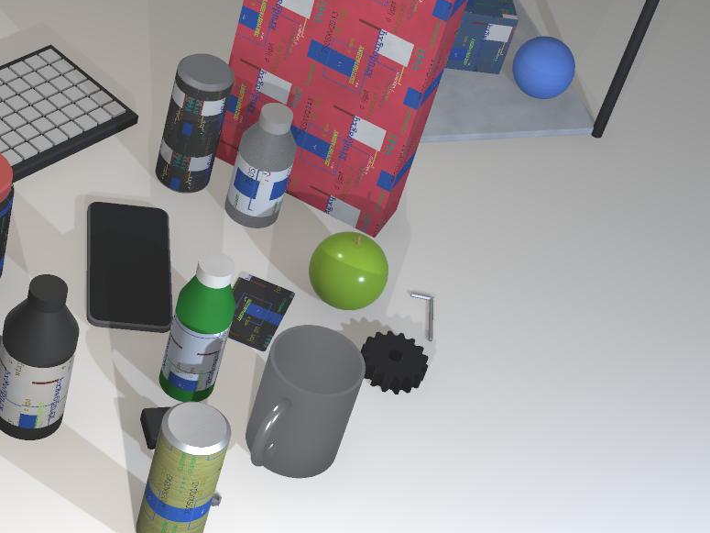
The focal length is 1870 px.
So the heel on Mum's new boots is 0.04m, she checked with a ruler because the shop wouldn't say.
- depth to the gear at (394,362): 1.66m.
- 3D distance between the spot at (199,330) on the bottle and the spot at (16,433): 0.17m.
